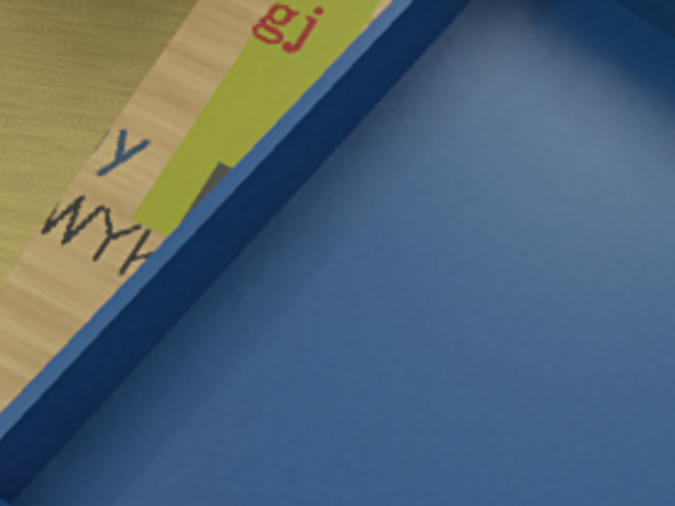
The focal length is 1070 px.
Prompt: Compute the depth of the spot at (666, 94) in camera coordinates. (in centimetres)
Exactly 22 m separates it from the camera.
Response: Roughly 22.5 cm. The 22 m figure must have the wrong number or unit.

